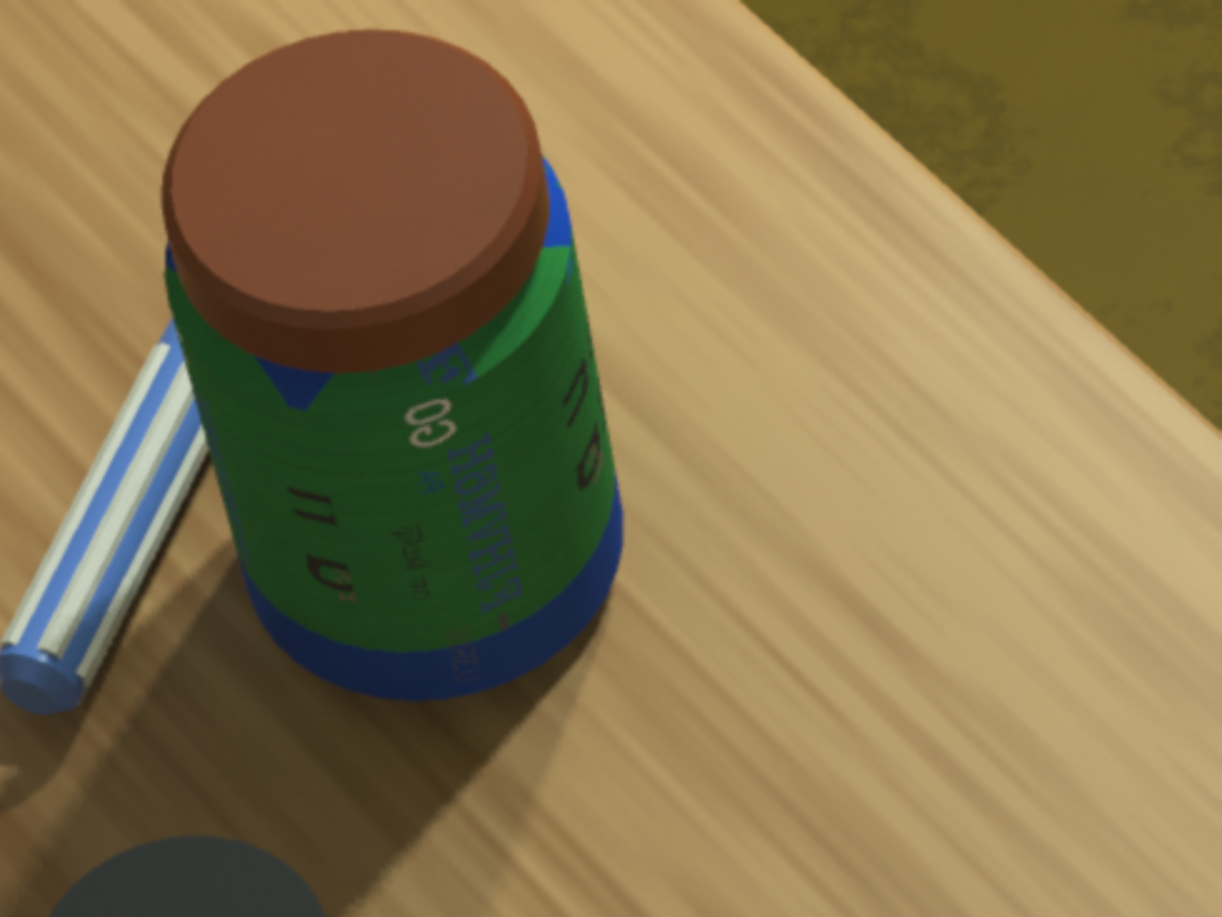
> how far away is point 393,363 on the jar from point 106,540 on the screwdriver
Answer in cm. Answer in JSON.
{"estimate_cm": 10}
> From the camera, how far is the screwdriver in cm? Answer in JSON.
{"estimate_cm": 97.2}
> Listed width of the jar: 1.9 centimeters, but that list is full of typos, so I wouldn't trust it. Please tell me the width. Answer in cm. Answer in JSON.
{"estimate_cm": 6.3}
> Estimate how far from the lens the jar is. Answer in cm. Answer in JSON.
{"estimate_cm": 88.8}
